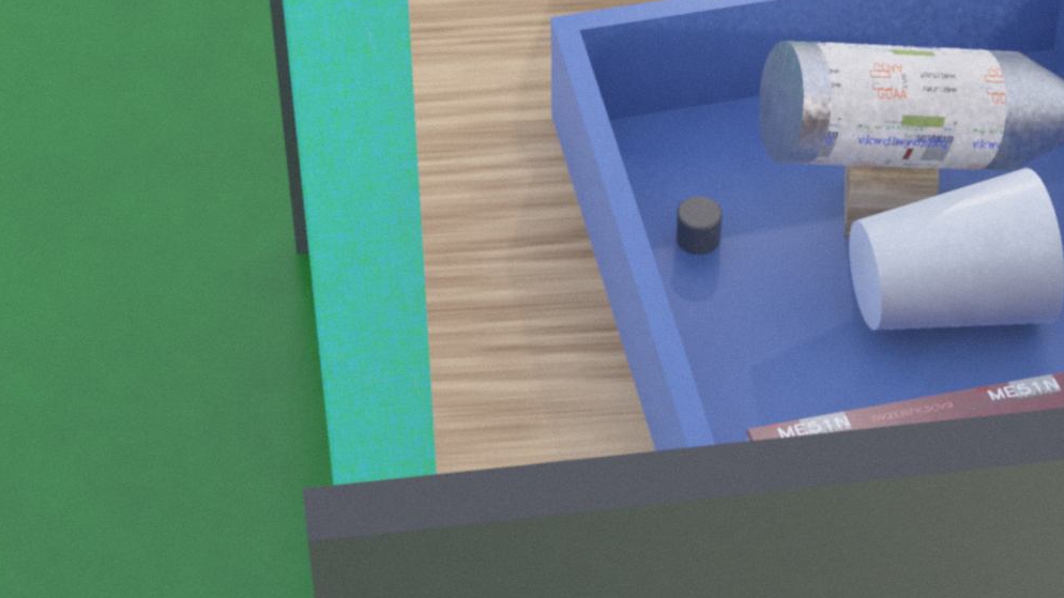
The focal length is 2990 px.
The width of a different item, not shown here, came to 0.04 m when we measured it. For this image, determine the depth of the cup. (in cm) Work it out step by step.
Physical span ≈ 6.8 cm
Edges: (945, 192), (967, 325)
Apparent span = √((967 - 945)² + (325 - 192)²) = 135 px
Distance from the camera = focal length × physical span / apparent span = 2990 × 6.8 / 135 = 150.6 cm
